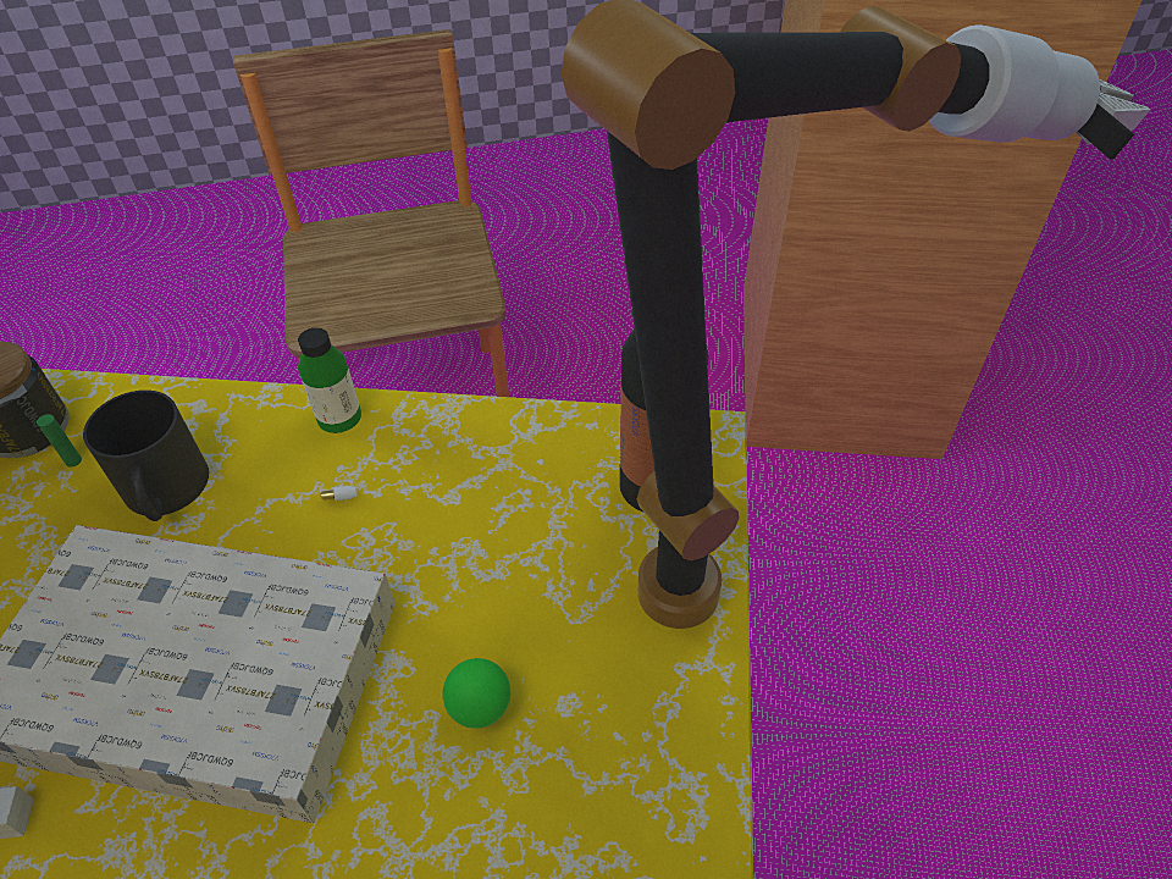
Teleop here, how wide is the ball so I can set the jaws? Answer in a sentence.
It measures about 5.5 centimetres.
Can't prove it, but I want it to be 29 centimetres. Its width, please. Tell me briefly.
Somewhere near 5.5 centimetres.
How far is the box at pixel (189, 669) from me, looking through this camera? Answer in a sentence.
It's about 76.1 centimetres away.
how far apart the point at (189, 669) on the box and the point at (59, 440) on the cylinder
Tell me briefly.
About 33.9 centimetres apart.
